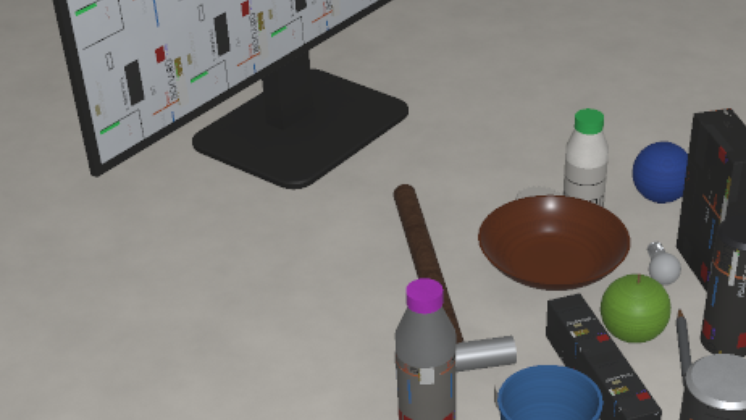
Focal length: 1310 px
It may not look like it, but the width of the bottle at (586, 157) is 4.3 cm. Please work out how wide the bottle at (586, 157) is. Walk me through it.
Physical size = 4.3 cm (your figure)
Answer: 4.3 cm
